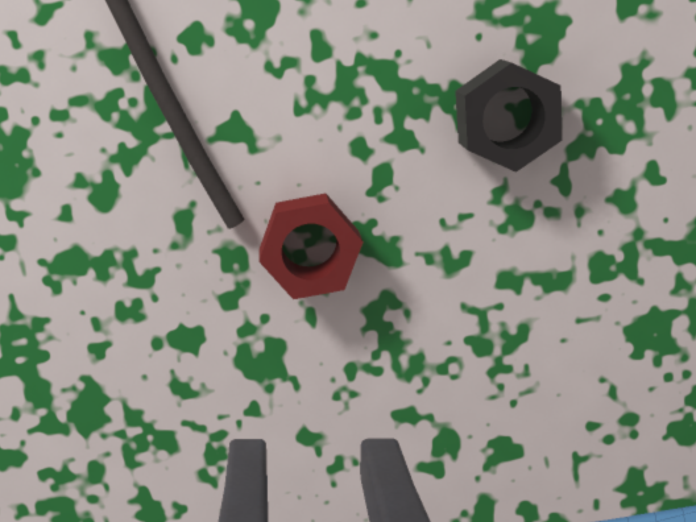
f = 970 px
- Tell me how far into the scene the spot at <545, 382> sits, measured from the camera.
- approx. 30.2cm
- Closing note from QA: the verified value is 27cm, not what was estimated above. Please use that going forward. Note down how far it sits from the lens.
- 27cm
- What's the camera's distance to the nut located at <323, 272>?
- approx. 24.7cm
